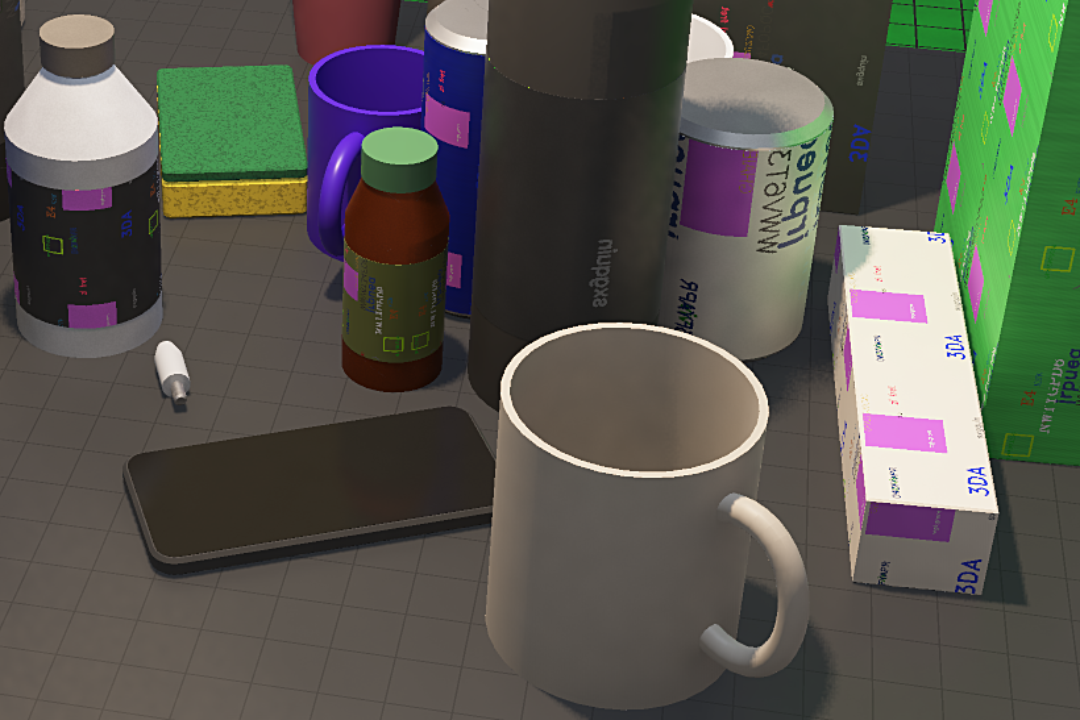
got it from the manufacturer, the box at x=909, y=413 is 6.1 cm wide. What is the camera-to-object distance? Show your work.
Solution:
Actual span ≈ 6.1 cm (your figure)
Endpoints: (837, 416), (979, 403)
Span in the image = √((979 - 837)² + (416 - 403)²) = 143 px
Focal length ≈ 2320 px
Distance from the camera = focal length × actual span / span in the image = 2320 × 6.1 / 143 = 99.0 cm
